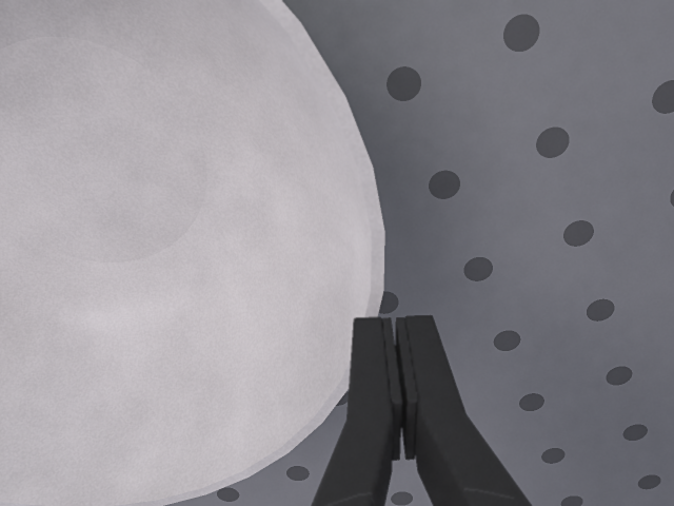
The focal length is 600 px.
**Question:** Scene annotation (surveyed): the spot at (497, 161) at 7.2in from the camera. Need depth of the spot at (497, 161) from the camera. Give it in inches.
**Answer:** 7.2in.

